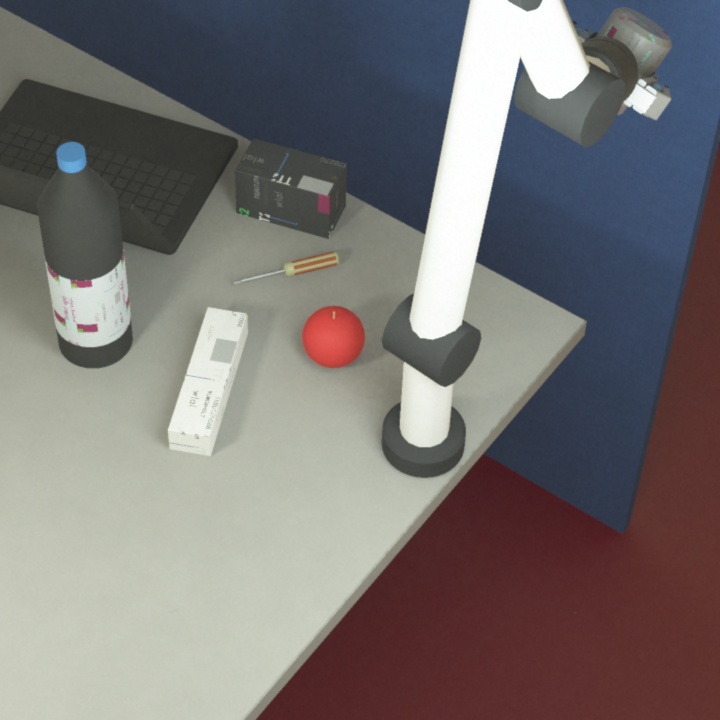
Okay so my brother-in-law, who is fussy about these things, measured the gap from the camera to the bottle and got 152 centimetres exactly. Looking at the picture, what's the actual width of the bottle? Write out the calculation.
Distance from the camera ≈ 152.0 cm (given)
Edge pixels: (45, 260), (123, 249)
Size in the image = √((123 - 45)² + (260 - 249)²) = 79 px
Focal length ≈ 1920 px
Physical size = distance from the camera · size in the image / focal length = 152.0 · 79 / 1920 = 6.3 cm
